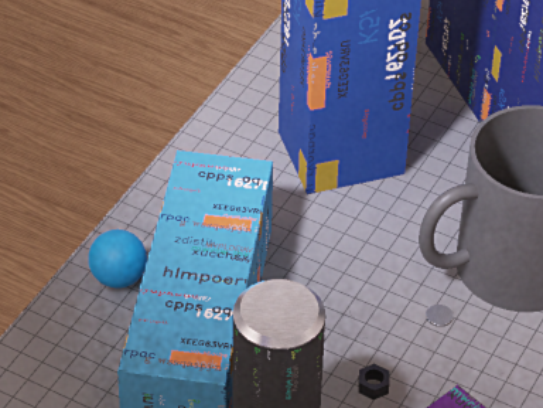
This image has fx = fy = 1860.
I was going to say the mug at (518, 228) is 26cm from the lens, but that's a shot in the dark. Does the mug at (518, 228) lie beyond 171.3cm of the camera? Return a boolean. False
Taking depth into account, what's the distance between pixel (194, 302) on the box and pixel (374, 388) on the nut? 12.9cm
